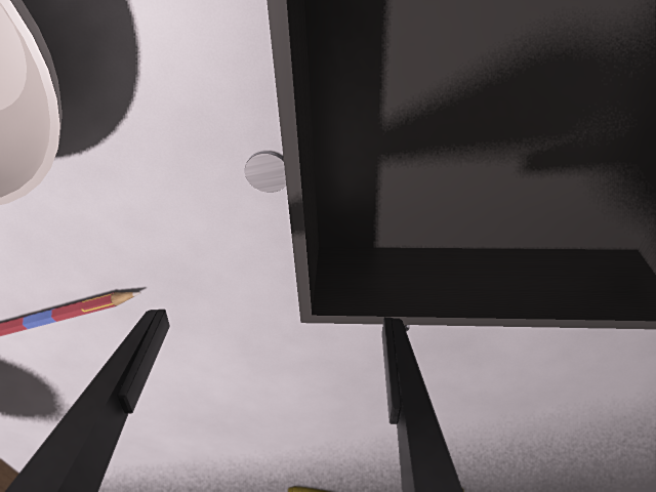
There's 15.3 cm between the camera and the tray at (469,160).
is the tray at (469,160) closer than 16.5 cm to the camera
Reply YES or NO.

YES.

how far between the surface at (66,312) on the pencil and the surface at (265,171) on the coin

About 12.3 cm.

